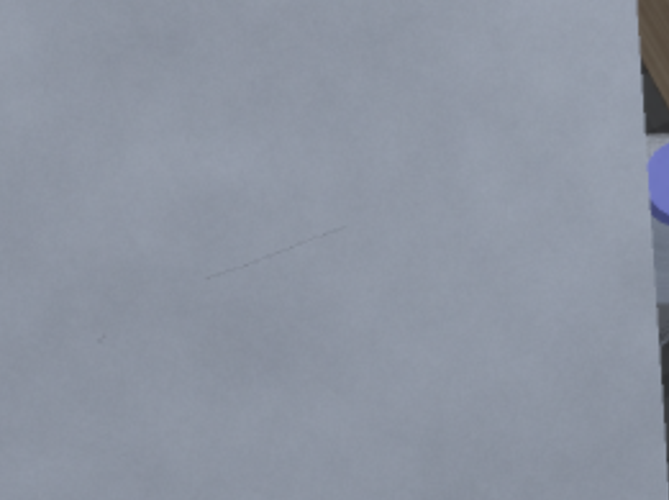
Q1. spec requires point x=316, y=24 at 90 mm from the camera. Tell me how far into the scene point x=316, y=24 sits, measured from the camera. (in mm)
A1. It's 771 mm away.

